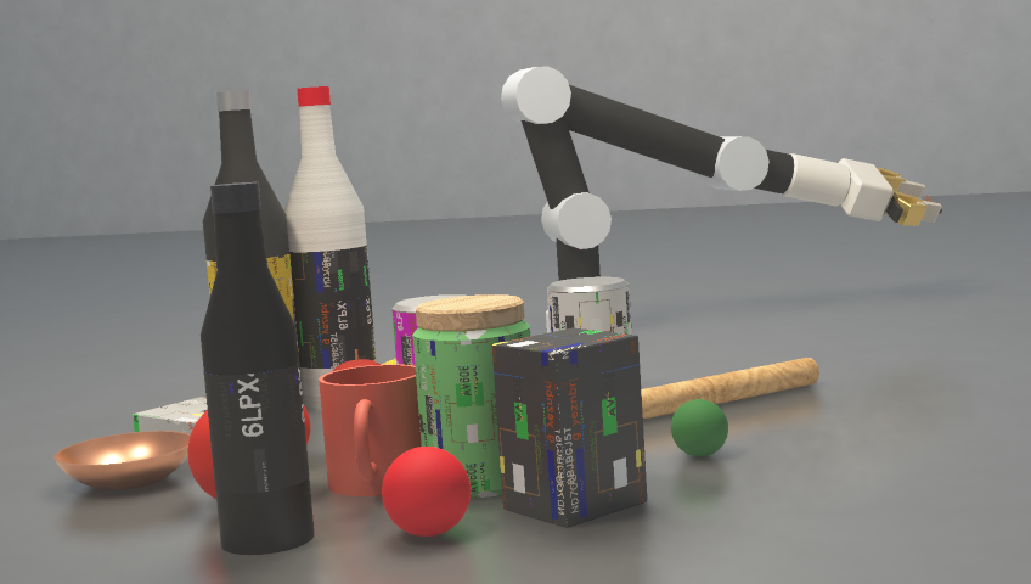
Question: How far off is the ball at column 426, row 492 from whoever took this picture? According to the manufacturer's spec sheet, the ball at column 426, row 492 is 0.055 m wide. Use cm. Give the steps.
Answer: True size = 5.5 cm, as given
Edge pixels: (382, 491), (469, 491)
Apparent size = 469 − 382 = 87 px
Focal length ≈ 1340 px
Depth = focal length × true size / apparent size = 1340 × 5.5 / 87 = 84.7 cm
